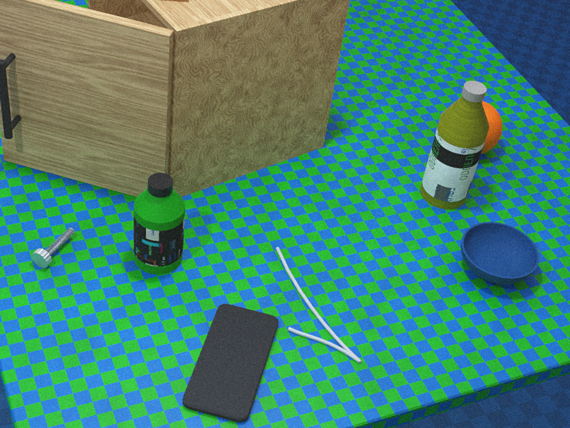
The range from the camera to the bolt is 118.1 cm.
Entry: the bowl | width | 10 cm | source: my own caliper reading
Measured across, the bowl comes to 10 cm.
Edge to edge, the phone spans 7.4 cm.
